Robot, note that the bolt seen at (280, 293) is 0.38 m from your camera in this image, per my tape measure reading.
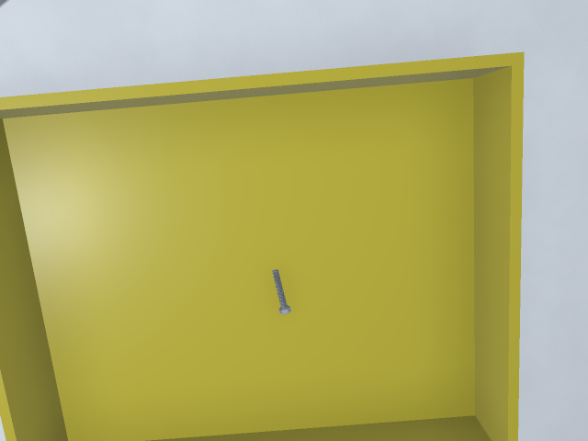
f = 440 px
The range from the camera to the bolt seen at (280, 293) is 0.38 m.
